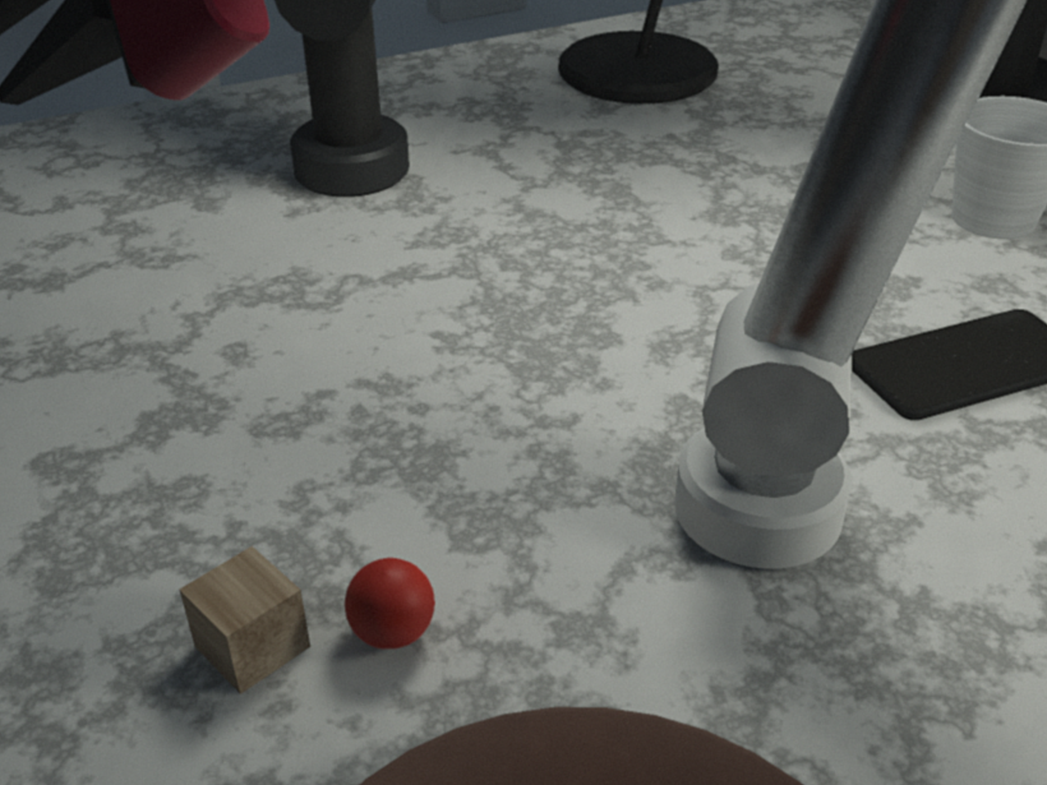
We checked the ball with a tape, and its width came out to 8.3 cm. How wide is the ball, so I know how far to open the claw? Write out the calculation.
Actual span = 8.3 cm (your figure)
There's nothing to calculate: the width is 8.3 cm.
